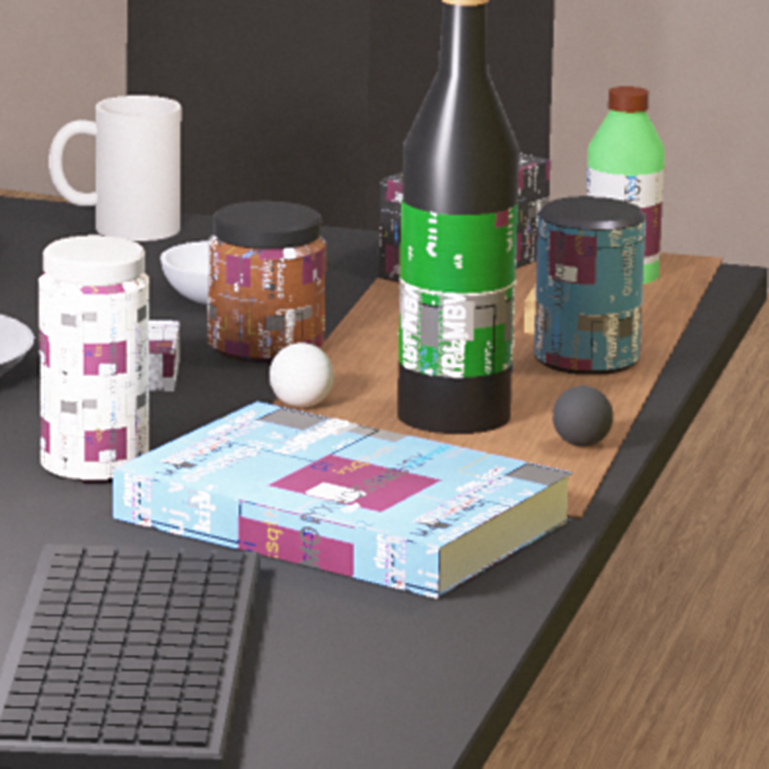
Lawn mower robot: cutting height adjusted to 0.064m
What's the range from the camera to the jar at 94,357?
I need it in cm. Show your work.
Actual size: about 15.5 cm
Opposite edges: (94, 237), (94, 482)
Apparent size = 482 - 237 = 245 px
Focal length: about 3840 px
Distance = focal length * actual size / apparent size = 3840 * 15.5 / 245 = 242.9 cm
